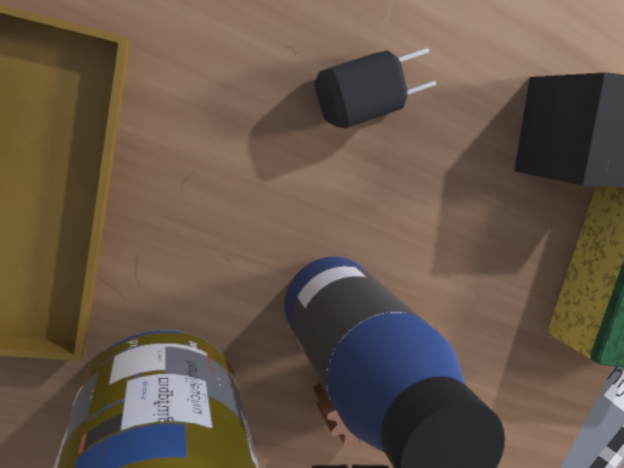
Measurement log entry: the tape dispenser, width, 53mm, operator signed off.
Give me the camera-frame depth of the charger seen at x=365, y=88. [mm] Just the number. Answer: 186
